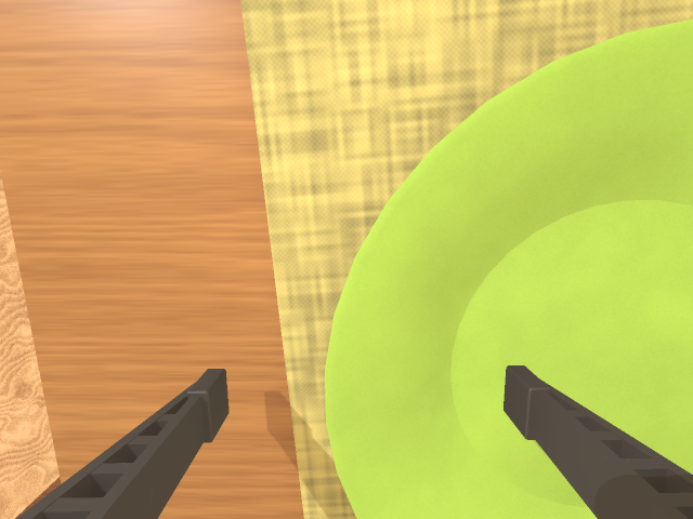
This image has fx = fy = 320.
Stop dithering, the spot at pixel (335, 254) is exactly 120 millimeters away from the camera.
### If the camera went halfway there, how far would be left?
60 millimeters

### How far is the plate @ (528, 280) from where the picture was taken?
116 millimeters

